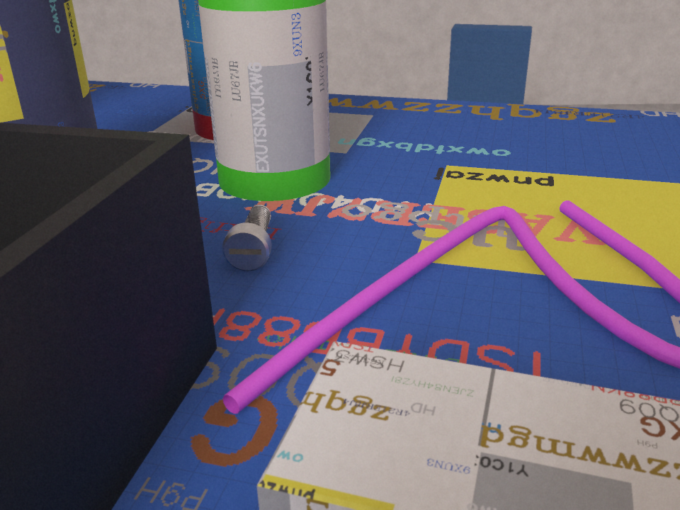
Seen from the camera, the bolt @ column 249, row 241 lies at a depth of 10.4 inches.
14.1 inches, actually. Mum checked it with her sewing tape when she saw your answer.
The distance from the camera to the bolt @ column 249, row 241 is 14.1 inches.
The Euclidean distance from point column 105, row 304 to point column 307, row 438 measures 3.1 inches.
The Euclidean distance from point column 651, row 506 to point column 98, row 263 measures 6.6 inches.
